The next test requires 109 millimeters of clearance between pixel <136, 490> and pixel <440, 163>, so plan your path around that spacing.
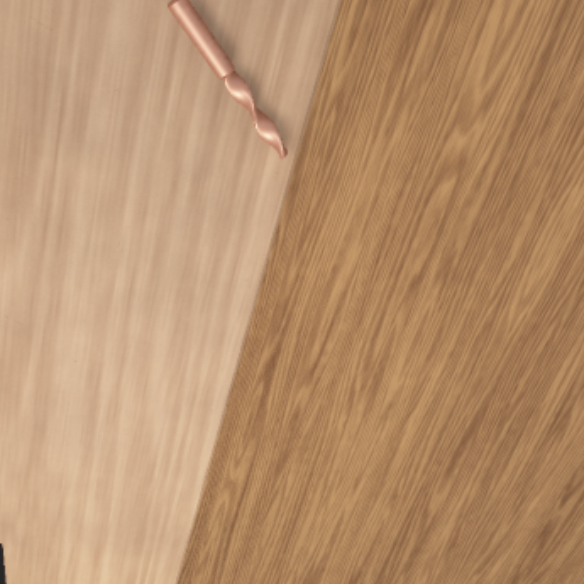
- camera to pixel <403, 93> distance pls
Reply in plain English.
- Approximately 1236 millimeters.
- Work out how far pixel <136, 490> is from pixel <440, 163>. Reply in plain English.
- About 953 millimeters, straight-line.
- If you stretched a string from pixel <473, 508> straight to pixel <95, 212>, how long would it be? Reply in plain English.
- I get 1561 millimeters.
